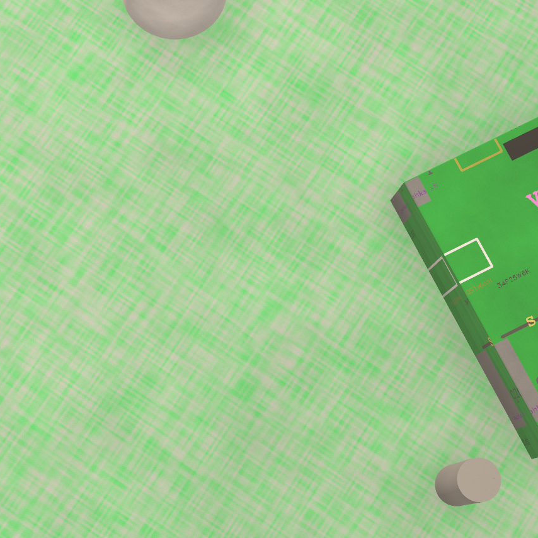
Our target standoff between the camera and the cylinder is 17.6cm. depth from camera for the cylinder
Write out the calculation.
Physical size ≈ 2.9 cm
Edge pixels: (462, 461), (473, 503)
Apparent size = √((473 − 462)² + (503 − 461)²) = 43 px
Focal length ≈ 1440 px
Depth = focal length × physical size / apparent size = 1440 × 2.9 / 43 = 97.1 cm
